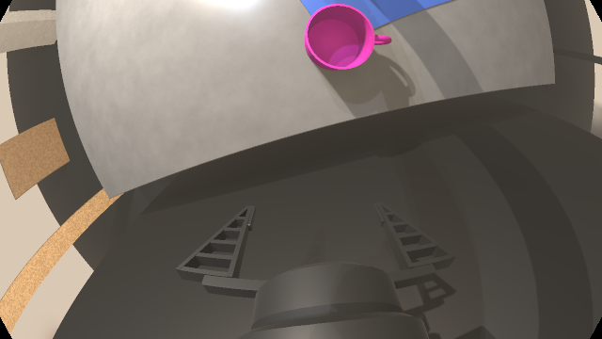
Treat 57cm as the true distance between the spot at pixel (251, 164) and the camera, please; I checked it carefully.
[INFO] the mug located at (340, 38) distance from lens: 25cm.
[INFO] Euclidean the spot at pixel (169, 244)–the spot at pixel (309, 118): 34cm.
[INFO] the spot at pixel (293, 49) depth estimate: 26cm.
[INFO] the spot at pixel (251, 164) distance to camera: 57cm.
